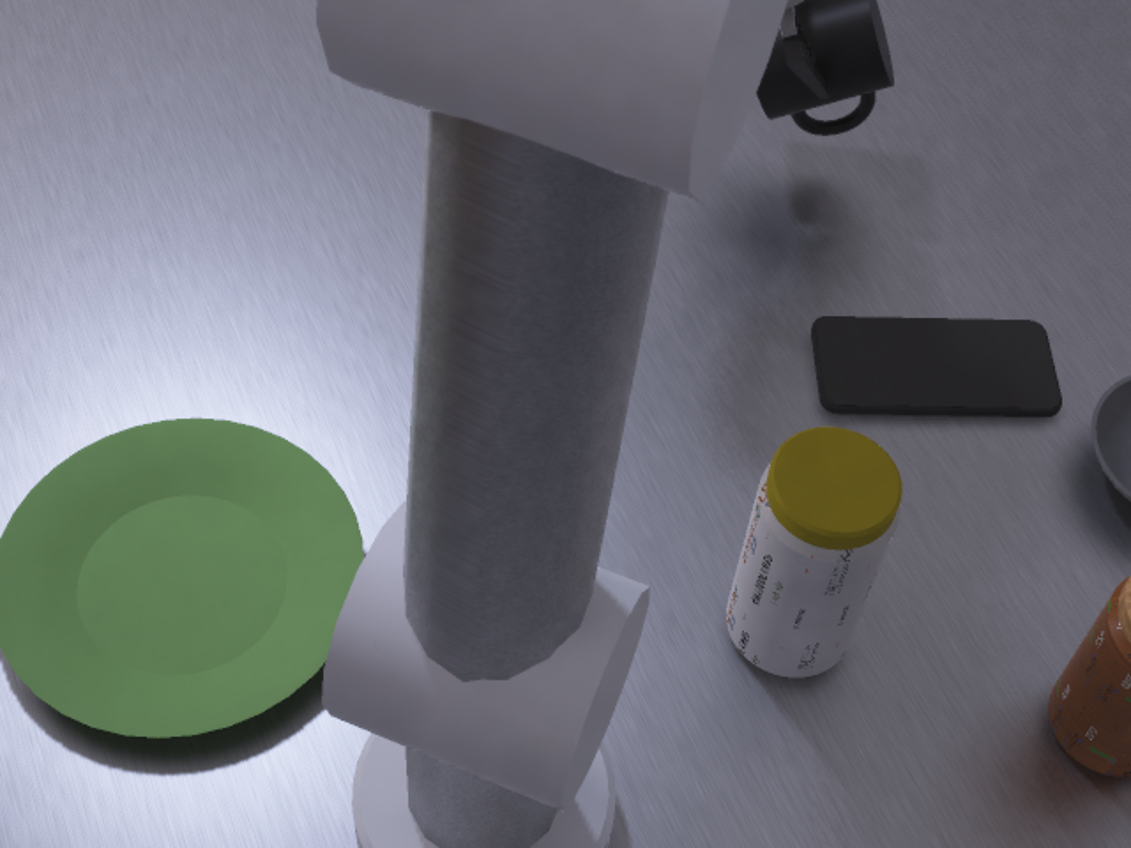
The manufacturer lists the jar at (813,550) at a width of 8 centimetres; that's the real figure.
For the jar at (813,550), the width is 8 centimetres.
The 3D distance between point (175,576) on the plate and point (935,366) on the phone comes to 55 centimetres.
